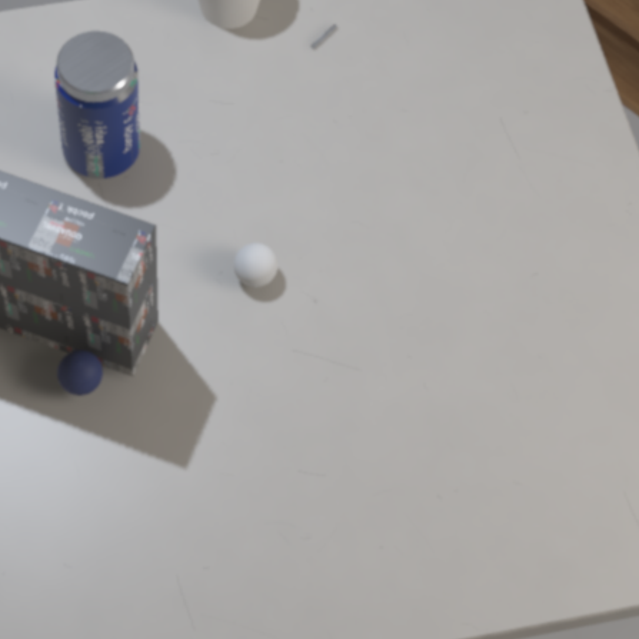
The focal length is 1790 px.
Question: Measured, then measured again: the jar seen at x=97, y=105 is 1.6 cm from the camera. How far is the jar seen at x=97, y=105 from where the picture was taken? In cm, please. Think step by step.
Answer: 1.6 cm can't be right, so I'll go by the picture.
Real size ≈ 7.1 cm
Edges: (57, 106), (137, 103)
Size in the image = √((137 - 57)² + (106 - 103)²) = 80 px
Depth = focal length × real size / size in the image = 1790 × 7.1 / 80 = 158.9 cm
